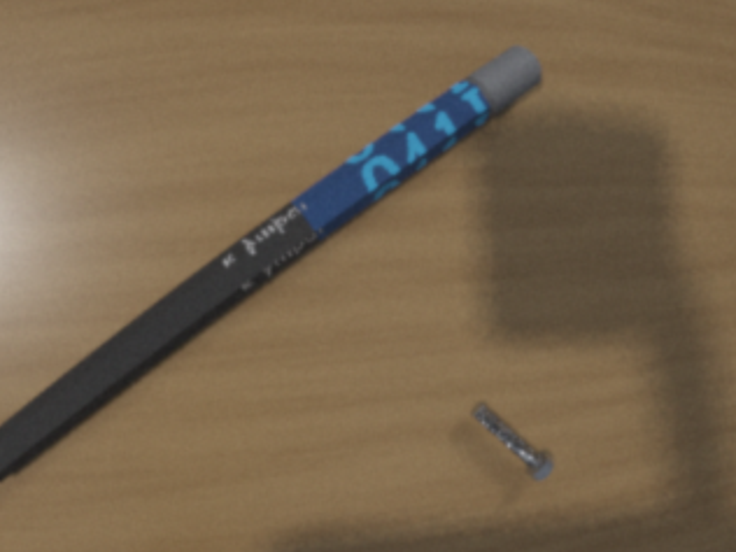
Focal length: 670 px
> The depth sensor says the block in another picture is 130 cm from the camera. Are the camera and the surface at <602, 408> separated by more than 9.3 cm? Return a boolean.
true
